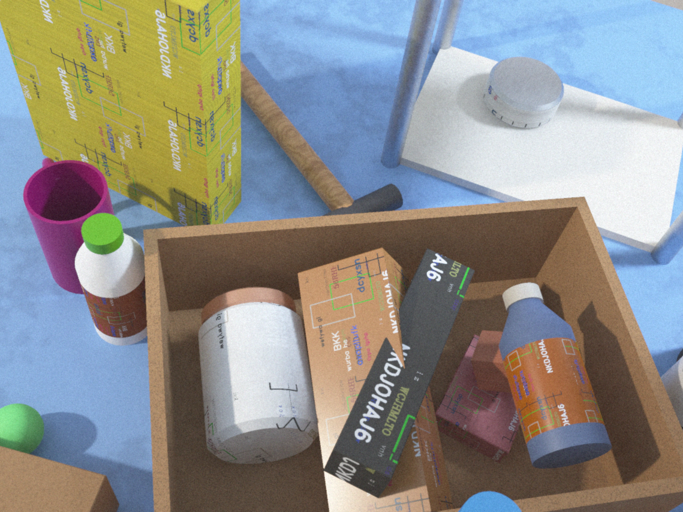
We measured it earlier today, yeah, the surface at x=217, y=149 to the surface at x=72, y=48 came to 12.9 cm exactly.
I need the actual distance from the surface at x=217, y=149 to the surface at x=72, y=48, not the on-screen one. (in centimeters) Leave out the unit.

12.9

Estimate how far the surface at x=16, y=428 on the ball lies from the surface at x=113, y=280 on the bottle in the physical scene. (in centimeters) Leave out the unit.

12.3

